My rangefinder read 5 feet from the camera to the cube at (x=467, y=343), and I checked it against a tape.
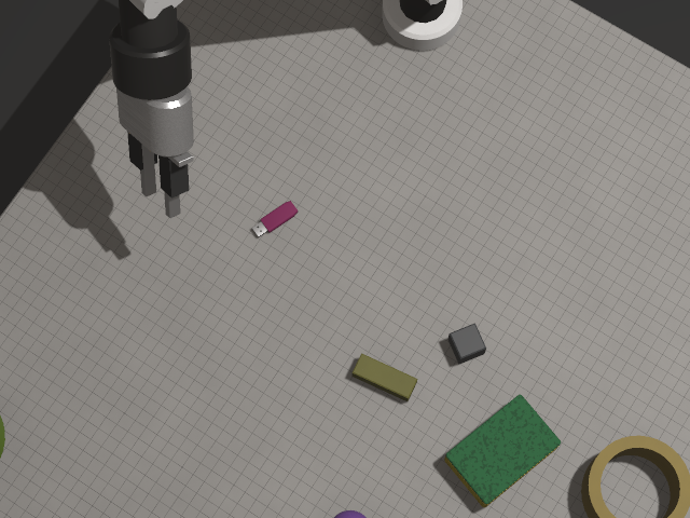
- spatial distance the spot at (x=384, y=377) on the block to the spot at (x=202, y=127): 1 foot
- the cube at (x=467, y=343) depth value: 5 feet
